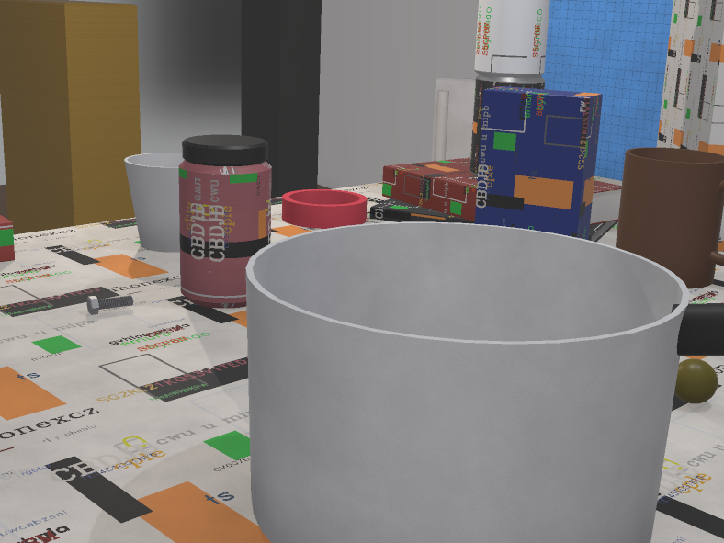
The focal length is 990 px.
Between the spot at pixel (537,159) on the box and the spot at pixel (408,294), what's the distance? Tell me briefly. Roughly 11.4 in in a straight line.
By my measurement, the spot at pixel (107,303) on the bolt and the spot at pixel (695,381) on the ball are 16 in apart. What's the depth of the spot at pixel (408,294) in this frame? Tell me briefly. The depth is 21.4 in.
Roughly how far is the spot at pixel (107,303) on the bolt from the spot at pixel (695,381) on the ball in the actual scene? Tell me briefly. I get 16 in.
